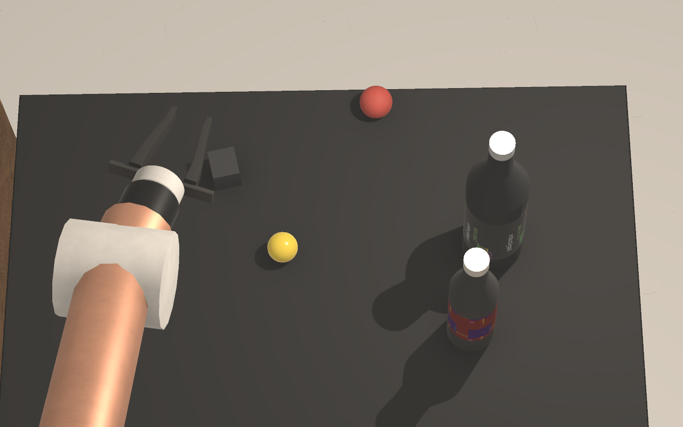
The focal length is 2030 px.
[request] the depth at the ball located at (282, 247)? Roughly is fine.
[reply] about 2.5 meters
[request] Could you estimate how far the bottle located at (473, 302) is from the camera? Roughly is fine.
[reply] about 2.4 meters
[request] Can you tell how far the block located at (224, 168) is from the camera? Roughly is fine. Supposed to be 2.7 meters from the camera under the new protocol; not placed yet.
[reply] about 2.6 meters
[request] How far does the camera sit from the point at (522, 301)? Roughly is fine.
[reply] about 2.6 meters
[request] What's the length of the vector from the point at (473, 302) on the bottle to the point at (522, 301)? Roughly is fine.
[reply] about 0.2 meters
